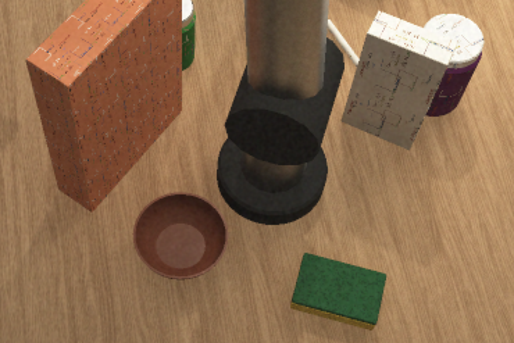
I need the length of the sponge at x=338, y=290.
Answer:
roughly 0.099 meters
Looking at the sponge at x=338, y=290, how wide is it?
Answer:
roughly 0.069 meters
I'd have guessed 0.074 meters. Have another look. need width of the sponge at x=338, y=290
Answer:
roughly 0.069 meters
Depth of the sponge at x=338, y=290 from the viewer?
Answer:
roughly 1.078 meters
